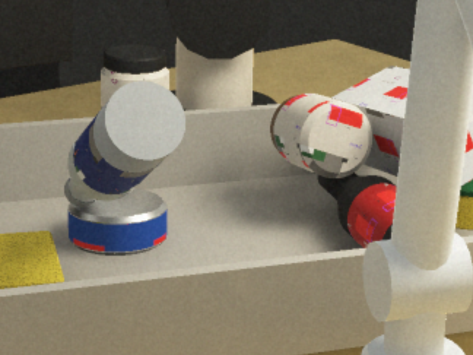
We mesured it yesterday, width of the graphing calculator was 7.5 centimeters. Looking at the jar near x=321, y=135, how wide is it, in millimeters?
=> 66 mm.
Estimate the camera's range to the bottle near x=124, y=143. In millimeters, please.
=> 1141 mm.
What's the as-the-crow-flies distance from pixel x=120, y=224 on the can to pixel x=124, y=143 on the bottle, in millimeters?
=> 207 mm.
